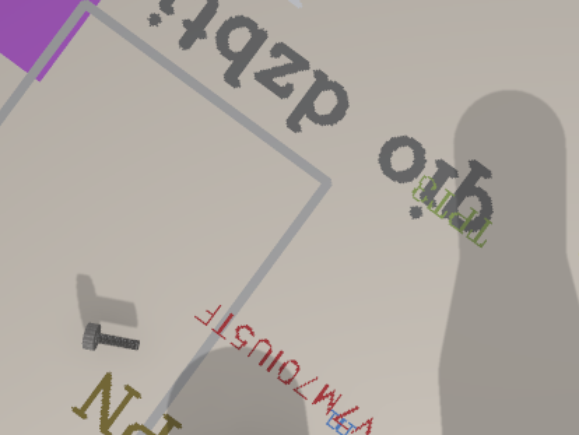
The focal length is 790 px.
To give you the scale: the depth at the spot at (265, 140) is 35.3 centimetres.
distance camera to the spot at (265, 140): 35.3 centimetres
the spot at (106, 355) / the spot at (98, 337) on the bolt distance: 1.2 centimetres
